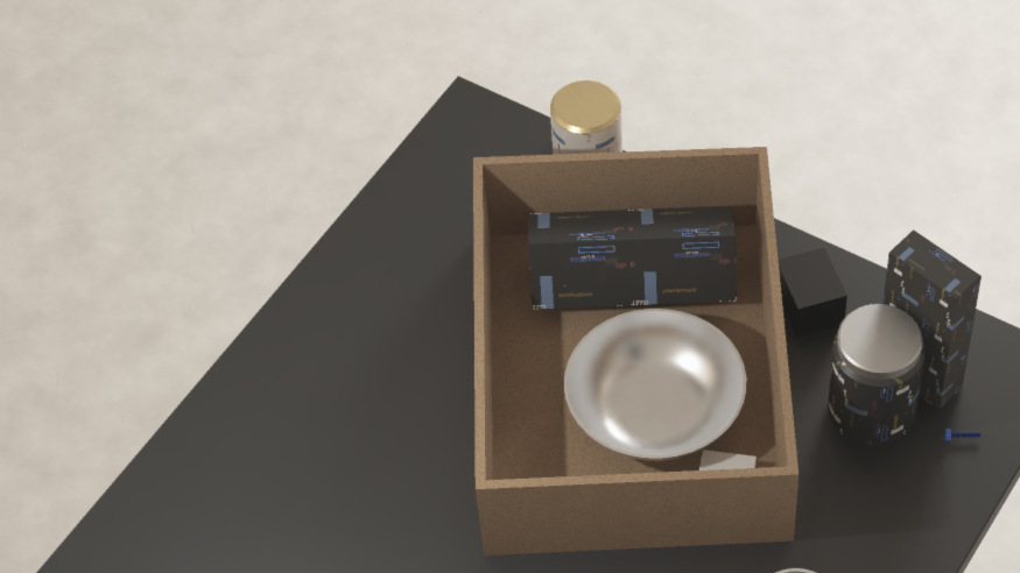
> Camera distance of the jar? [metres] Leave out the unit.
2.26
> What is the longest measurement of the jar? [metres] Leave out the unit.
0.14
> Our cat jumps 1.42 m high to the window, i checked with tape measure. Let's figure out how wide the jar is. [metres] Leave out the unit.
0.09
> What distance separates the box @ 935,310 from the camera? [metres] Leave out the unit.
2.27
